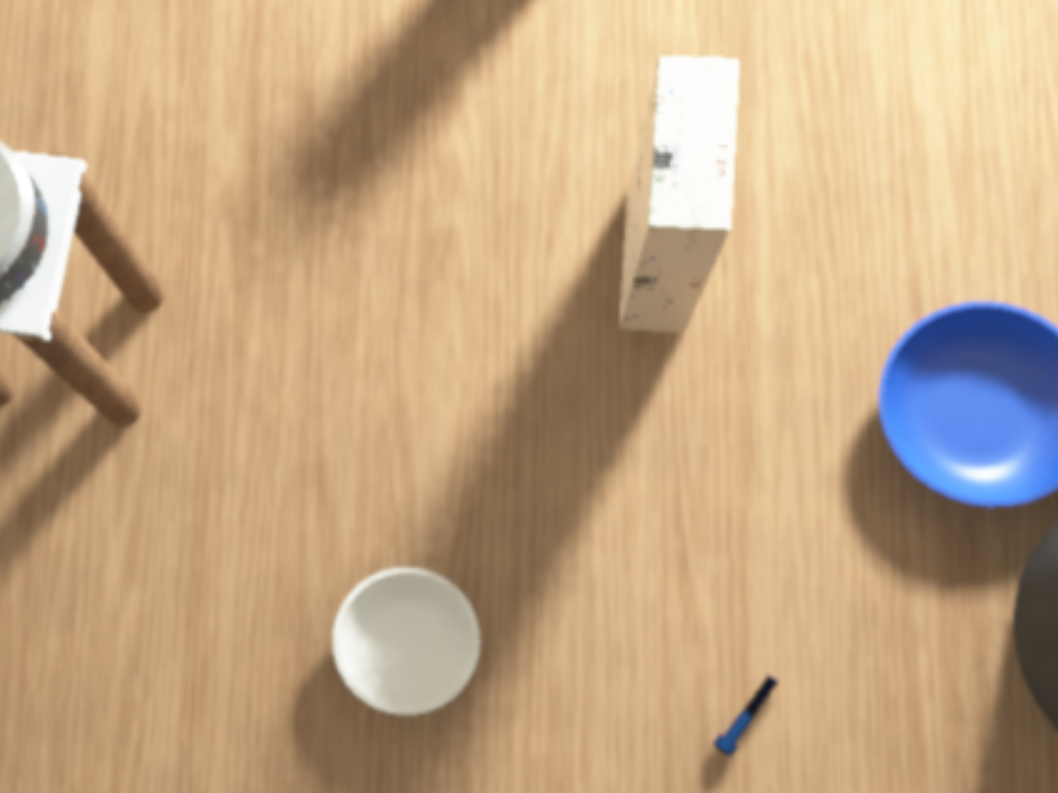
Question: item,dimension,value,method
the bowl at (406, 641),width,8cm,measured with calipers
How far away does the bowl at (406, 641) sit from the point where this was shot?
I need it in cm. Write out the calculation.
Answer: Real span ~ 8.0 cm (as stated)
Opposite edges: (341, 608), (471, 673)
Span in the image = sqrt((471 - 341)**2 + (673 - 608)**2) = 145 px
Focal length ~ 1490 px
Depth = focal length * real span / span in the image = 1490 * 8.0 / 145 = 82.2 cm
